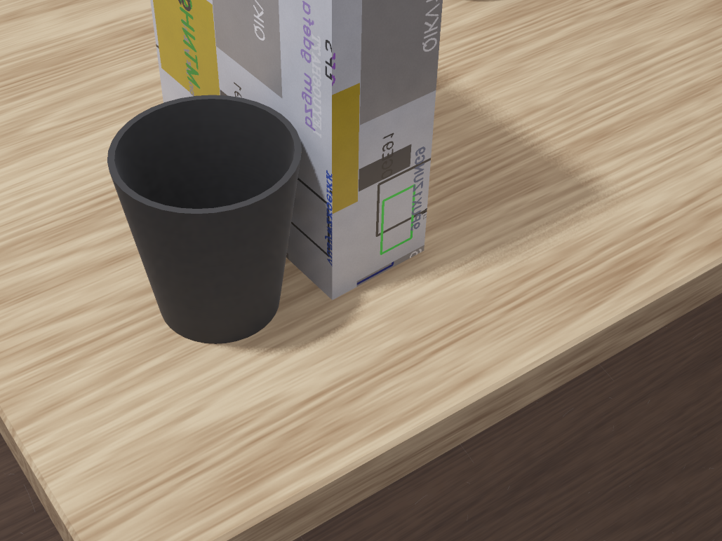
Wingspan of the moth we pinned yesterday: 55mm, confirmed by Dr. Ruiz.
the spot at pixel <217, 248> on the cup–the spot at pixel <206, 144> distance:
72mm
